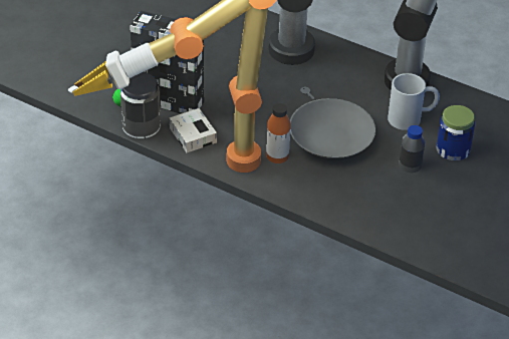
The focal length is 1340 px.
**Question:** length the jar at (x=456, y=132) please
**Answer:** About 0.12 m, I think.

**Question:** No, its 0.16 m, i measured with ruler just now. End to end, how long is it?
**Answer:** It's 0.16 m long.

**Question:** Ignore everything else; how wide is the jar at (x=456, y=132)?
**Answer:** 0.1 m

